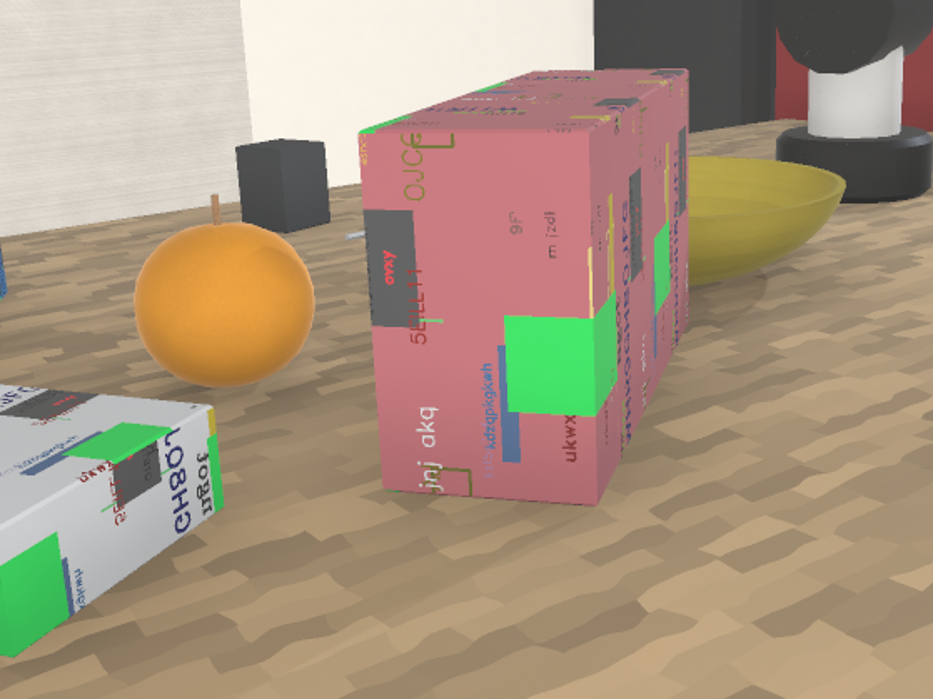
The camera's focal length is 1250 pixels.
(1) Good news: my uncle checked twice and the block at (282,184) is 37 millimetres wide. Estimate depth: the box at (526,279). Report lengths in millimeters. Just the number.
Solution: 242
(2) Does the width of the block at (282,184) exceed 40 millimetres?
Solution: Nope.
